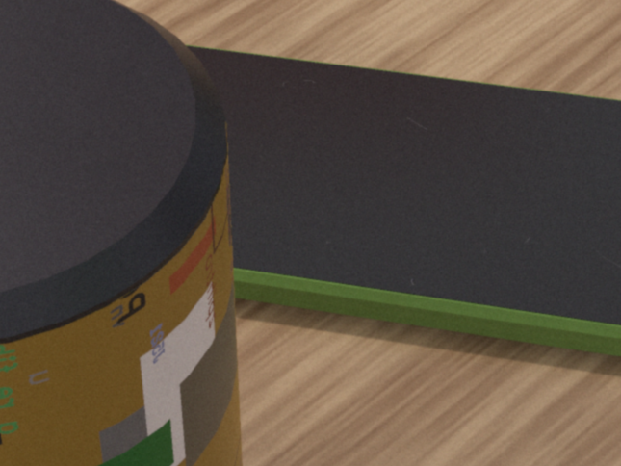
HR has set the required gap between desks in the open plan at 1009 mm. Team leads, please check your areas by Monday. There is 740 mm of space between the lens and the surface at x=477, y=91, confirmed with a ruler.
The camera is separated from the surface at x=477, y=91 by 740 mm.
